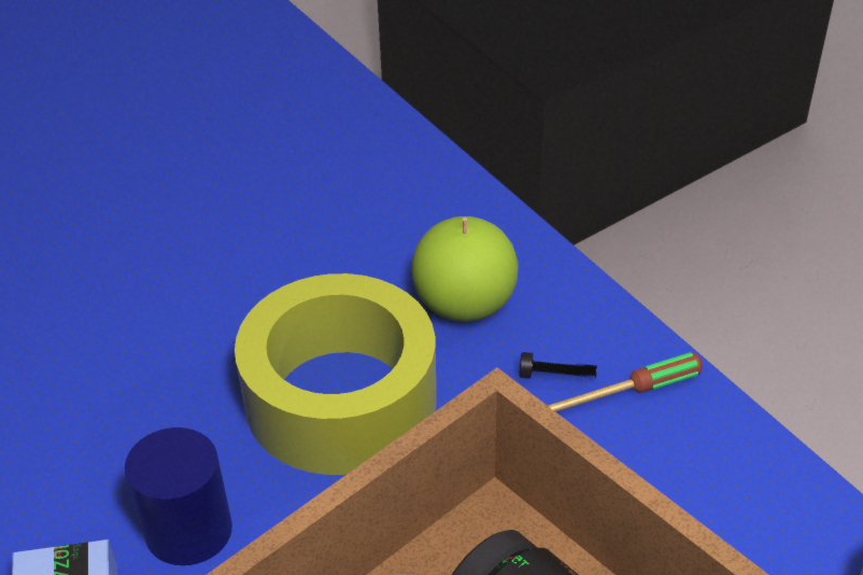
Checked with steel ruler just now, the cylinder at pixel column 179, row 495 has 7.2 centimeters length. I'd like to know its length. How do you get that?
Physical size ≈ 7.2 cm (given)
So the length is 7.2 cm.
